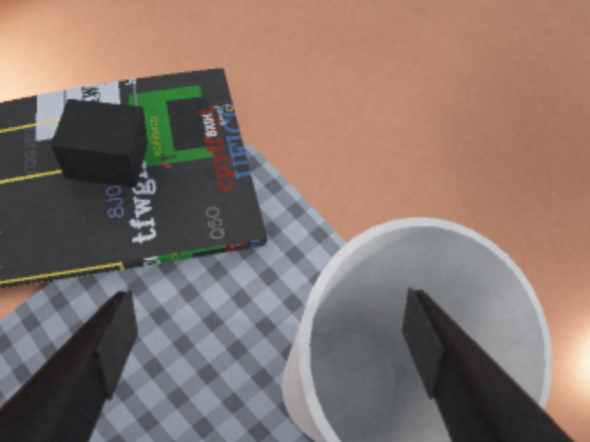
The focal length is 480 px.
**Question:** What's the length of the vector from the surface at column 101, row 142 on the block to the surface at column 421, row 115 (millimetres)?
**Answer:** 208 mm

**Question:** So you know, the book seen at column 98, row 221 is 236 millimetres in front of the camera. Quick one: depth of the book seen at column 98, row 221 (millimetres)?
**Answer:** 236 mm from the camera.

